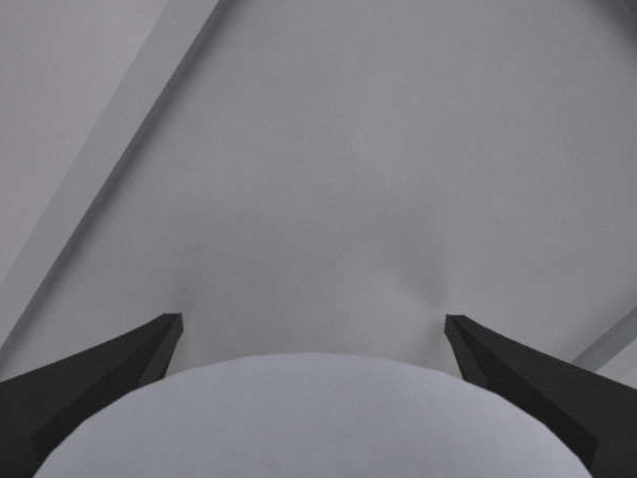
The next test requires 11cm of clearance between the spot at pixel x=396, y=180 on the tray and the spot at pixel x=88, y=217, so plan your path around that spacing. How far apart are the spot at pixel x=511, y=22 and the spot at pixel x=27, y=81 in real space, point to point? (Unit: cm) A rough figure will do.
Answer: 11cm.
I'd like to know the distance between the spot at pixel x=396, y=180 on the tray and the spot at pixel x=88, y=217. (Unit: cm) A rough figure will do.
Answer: 7cm.
